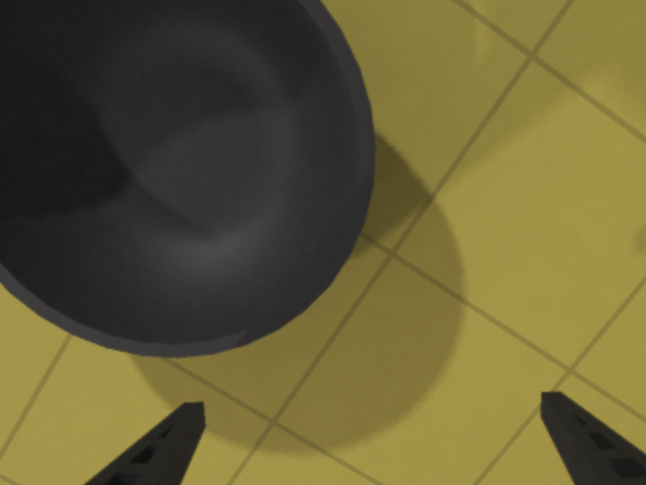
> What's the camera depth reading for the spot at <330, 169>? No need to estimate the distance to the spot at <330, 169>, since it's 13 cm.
13 cm.
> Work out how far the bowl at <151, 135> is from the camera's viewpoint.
About 14 cm.
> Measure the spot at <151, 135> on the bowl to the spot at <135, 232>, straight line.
About 2 cm.
